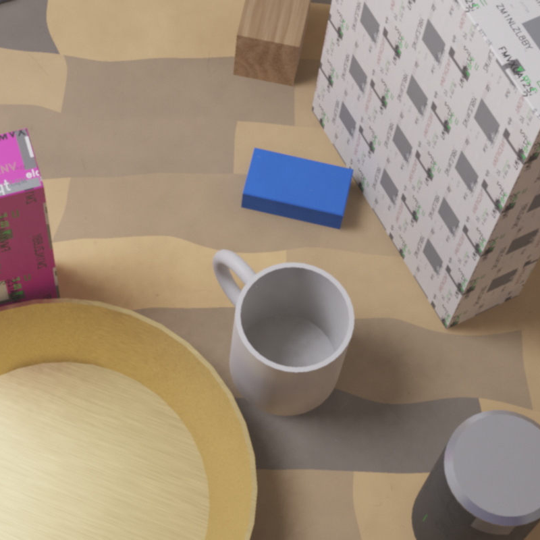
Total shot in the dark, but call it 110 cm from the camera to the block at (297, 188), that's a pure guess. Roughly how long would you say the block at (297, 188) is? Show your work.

Depth ≈ 98.4 cm
Edges: (247, 177), (346, 199)
Size in the image = √((346 - 247)² + (199 - 177)²) = 101 px
Focal length ≈ 1470 px
Physical size = depth · size in the image / focal length = 98.4 · 101 / 1470 = 6.8 cm
